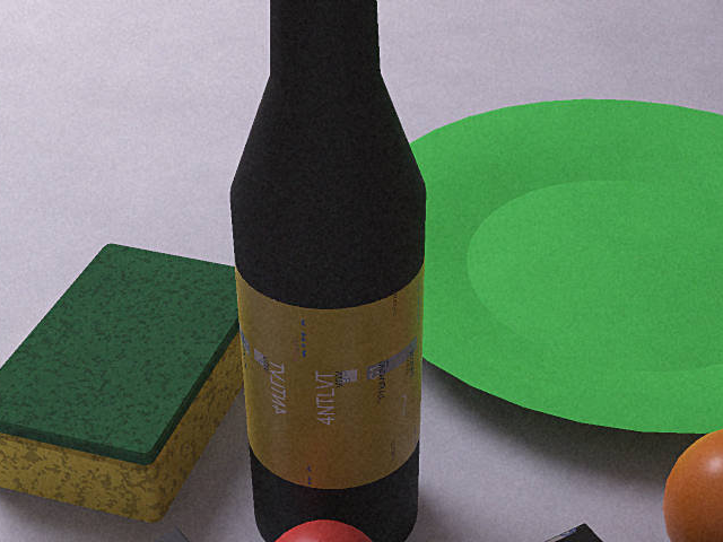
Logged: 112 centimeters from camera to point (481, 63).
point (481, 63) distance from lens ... 112 centimeters.
